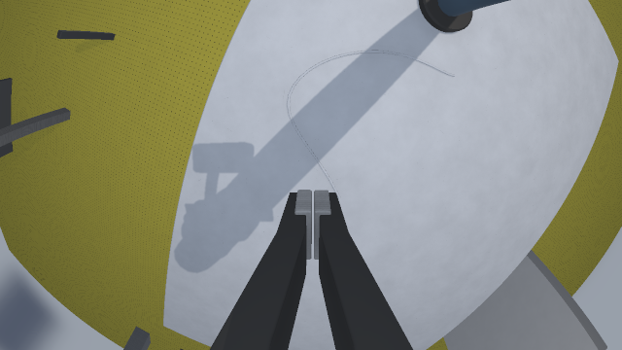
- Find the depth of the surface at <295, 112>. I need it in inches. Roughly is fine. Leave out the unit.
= 14
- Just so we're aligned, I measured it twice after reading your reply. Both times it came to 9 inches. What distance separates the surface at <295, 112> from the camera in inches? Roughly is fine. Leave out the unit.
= 9
